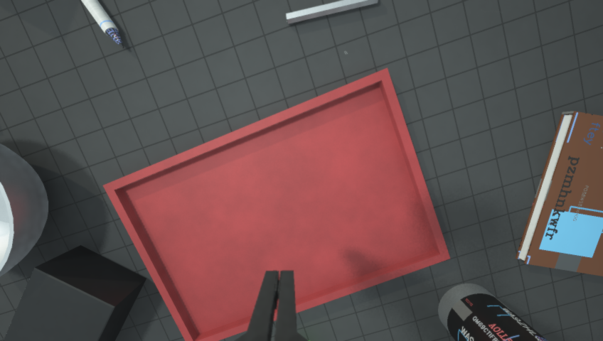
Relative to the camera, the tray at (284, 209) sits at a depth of 21.6 centimetres.
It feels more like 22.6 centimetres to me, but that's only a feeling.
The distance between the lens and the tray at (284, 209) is 21.6 centimetres.
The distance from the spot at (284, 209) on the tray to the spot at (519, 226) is 22.5 centimetres.
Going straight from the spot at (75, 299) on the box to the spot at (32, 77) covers 19.6 centimetres.
